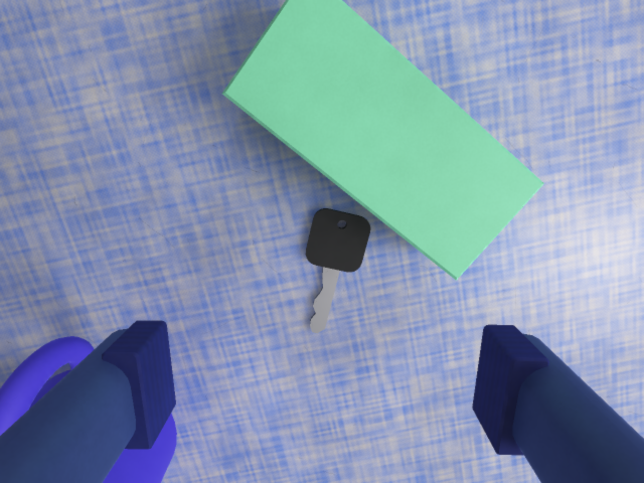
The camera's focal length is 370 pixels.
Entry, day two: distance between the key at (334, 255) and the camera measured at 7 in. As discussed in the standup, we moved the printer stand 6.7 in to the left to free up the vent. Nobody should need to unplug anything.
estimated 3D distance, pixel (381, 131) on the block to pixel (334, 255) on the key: 3 in
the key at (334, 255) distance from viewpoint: 7 in
